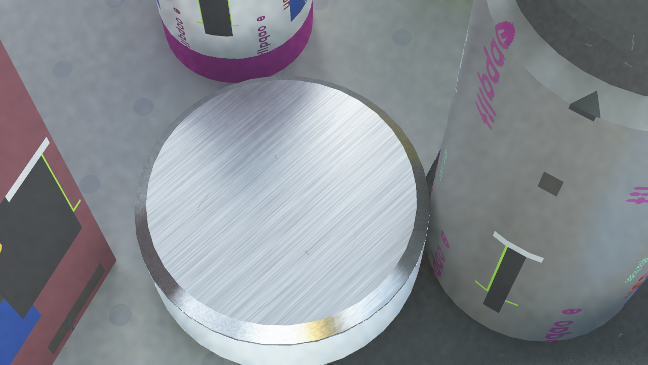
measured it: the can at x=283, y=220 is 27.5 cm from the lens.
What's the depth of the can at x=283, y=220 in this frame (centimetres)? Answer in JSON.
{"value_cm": 27.5}
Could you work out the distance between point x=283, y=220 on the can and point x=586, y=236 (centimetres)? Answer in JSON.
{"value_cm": 8.9}
